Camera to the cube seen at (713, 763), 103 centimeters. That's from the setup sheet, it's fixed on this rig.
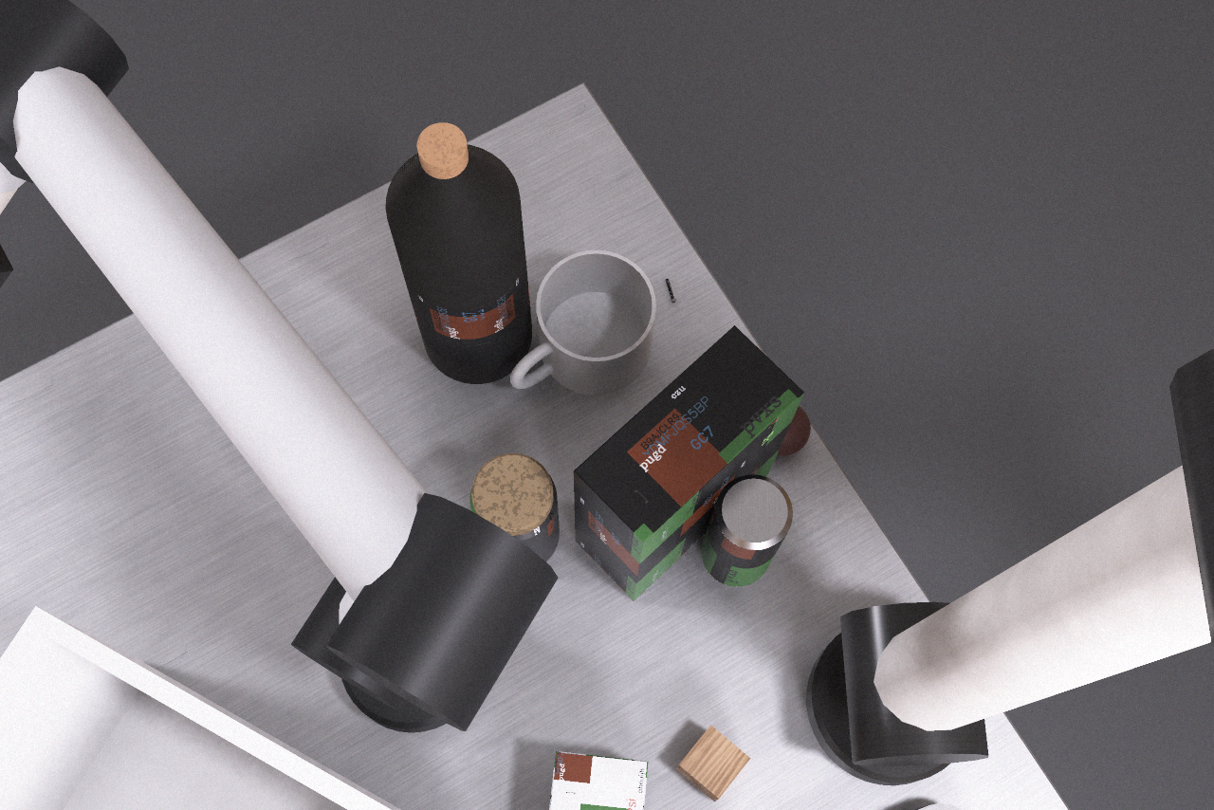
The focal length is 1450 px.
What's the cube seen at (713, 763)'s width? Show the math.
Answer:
Distance from the camera = 103.0 cm (given)
Edge pixels: (692, 747), (732, 779)
Span in the image = √((732 - 692)² + (779 - 747)²) = 51 px
Real span = distance from the camera × span in the image / focal length = 103.0 × 51 / 1450 = 3.6 cm
